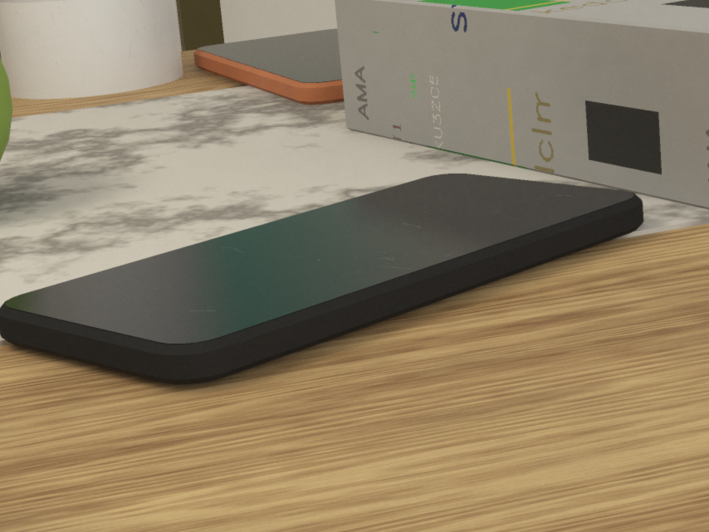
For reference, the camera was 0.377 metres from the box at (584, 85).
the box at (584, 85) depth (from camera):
0.377 metres
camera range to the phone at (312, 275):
0.305 metres
